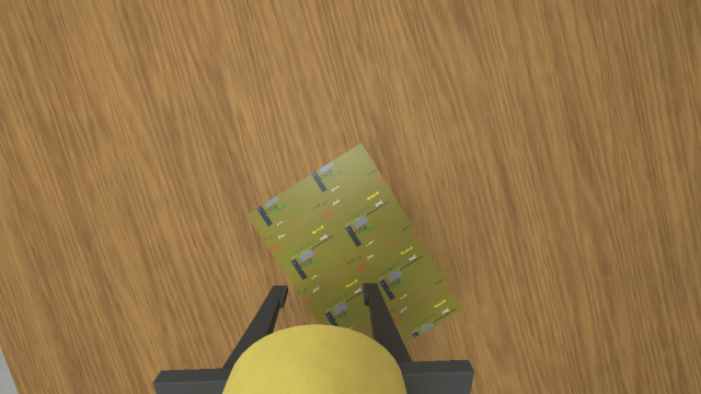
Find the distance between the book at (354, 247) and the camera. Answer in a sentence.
It's 0.249 m away.
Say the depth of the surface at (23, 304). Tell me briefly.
Around 0.291 m.
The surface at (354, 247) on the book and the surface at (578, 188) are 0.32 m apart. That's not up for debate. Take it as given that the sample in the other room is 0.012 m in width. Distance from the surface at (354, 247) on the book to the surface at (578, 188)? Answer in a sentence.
I get 0.32 m.
